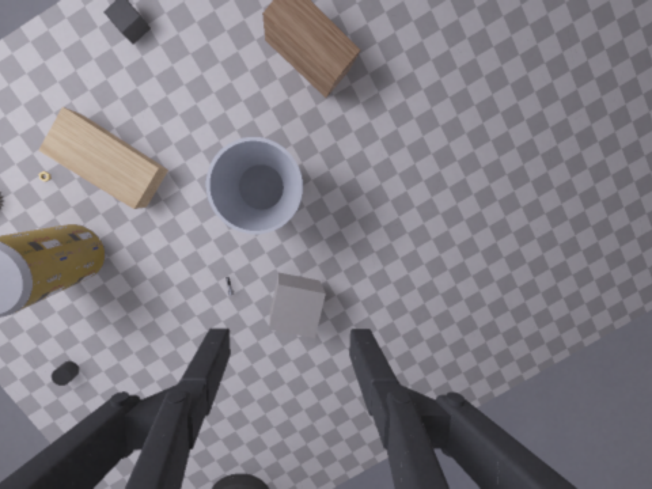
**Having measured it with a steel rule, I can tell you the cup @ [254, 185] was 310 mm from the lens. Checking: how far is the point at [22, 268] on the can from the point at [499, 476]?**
276 mm.

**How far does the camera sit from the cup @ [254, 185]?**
310 mm.

